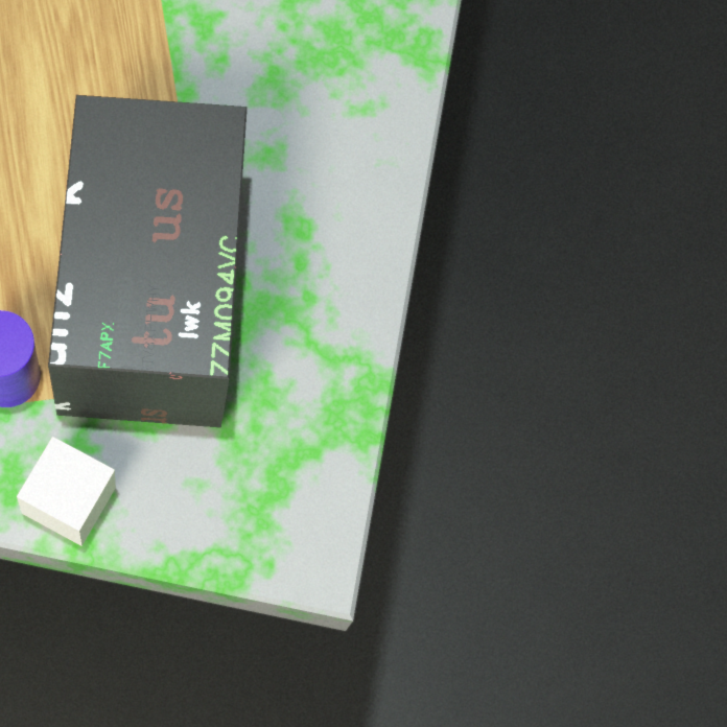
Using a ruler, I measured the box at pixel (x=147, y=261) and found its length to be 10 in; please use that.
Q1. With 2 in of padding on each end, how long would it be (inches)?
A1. It works out to 14 in.

